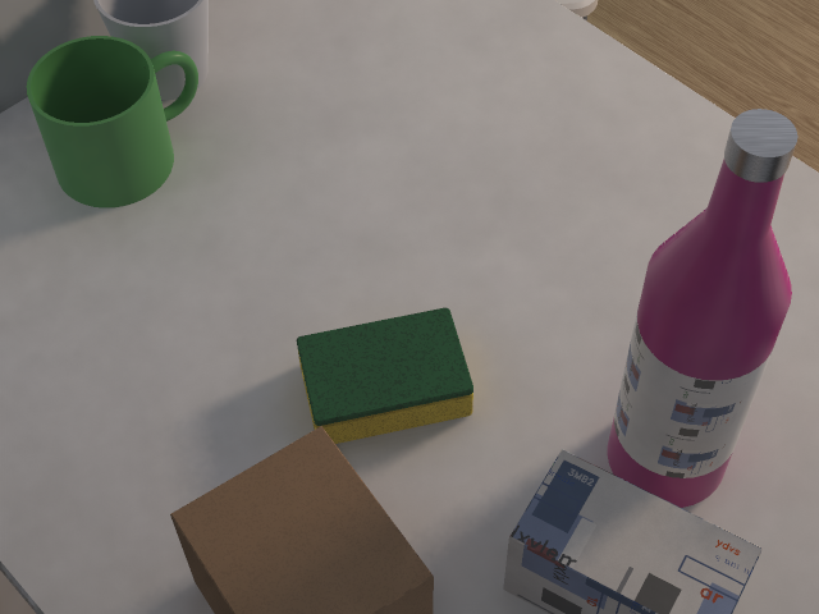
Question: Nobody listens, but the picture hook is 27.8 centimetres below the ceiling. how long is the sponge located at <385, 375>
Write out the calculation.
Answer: Distance from the camera ≈ 83.4 cm
Opposite edges: (307, 392), (465, 360)
Size in pixels = √((465 − 307)² + (392 − 360)²) = 161 px
Focal length ≈ 1300 px
Actual size = distance from the camera × size in pixels ÷ focal length = 83.4 × 161 ÷ 1300 = 10.3 cm
